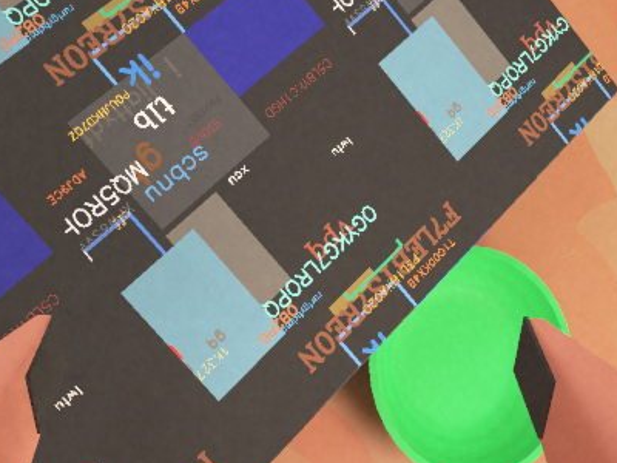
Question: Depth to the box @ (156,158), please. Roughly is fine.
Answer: Roughly 21 centimeters

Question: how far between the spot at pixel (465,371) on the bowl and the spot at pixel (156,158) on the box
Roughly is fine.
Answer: Roughly 15 centimeters

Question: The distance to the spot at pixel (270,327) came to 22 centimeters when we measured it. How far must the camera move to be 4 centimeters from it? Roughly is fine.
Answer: 18 centimeters

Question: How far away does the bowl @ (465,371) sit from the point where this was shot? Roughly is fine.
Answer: Roughly 31 centimeters

